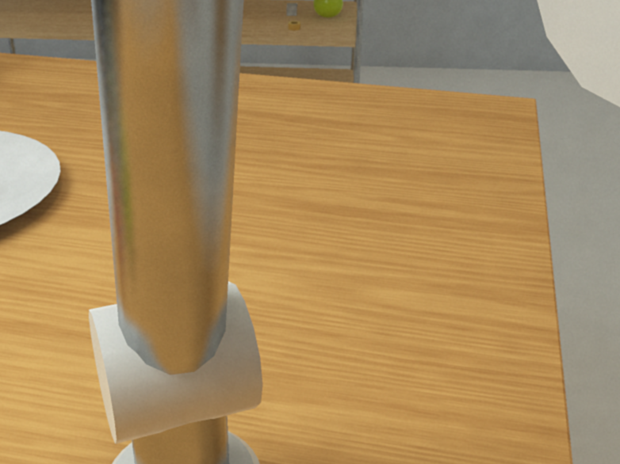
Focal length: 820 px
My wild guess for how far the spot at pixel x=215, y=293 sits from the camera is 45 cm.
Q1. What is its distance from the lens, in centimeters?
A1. 34.3 cm.

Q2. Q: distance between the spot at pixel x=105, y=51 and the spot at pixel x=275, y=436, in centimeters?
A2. 31.4 cm.

